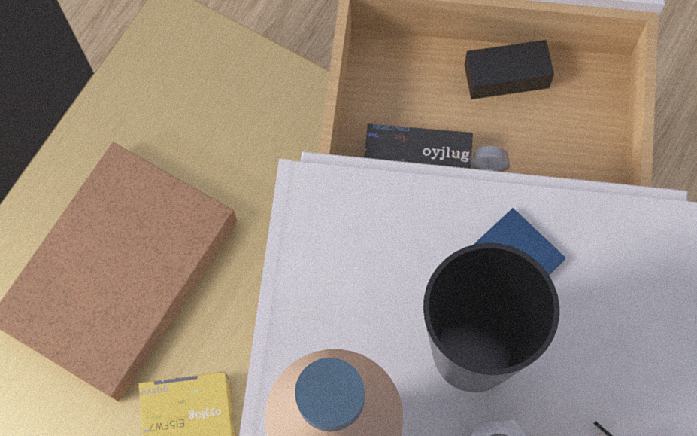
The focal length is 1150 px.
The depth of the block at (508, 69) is 93.6 cm.
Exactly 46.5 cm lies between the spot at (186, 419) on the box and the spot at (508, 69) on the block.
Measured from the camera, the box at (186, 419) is 111.8 cm away.
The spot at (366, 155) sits 91 cm from the camera.
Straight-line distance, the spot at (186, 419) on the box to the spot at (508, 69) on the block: 46.5 cm.
